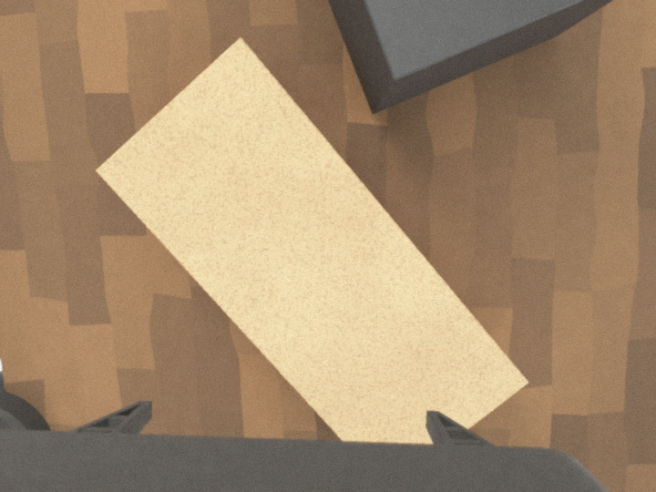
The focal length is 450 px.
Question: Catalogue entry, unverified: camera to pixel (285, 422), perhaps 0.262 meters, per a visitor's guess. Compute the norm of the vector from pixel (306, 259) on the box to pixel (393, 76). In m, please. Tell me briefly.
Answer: I'd say 0.1 meters.

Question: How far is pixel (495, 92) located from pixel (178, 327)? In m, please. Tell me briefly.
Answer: Close to 0.263 meters.

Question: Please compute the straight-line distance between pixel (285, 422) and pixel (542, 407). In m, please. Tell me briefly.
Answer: Around 0.183 meters.

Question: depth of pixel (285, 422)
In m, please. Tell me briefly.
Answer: About 0.318 meters from the camera.

